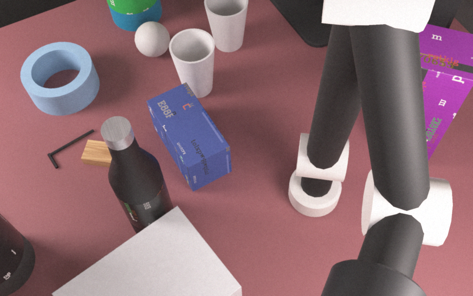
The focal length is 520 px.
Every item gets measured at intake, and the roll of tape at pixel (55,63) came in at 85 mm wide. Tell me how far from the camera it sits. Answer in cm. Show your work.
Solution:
True span = 8.5 cm (as stated)
Opposite edges: (28, 92), (93, 64)
Span in the image = √((93 − 28)² + (92 − 64)²) = 71 px
Depth = focal length × true span ÷ span in the image = 520 × 8.5 ÷ 71 = 62.3 cm
